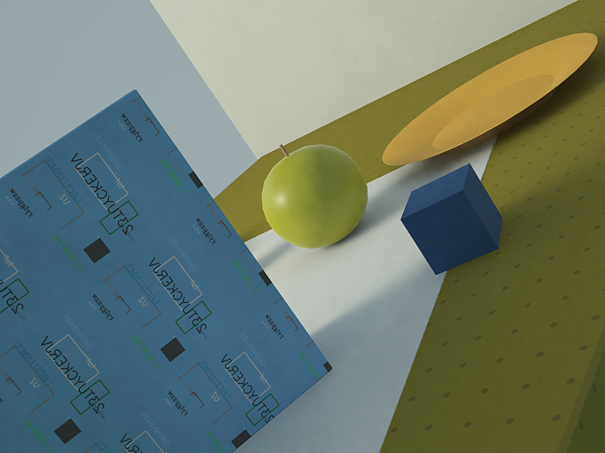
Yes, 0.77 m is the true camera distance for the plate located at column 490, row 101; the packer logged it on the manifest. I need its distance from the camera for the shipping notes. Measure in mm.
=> 770
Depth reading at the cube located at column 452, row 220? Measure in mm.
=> 469
